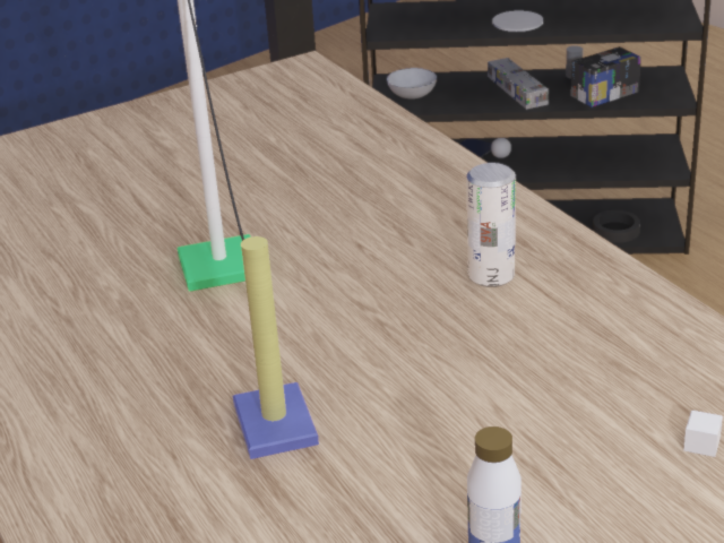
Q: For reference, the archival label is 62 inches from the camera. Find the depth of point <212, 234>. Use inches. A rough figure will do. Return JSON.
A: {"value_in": 60}
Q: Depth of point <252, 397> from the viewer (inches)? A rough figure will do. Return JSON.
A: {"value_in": 51}
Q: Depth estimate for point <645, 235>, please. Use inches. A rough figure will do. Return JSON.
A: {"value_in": 110}
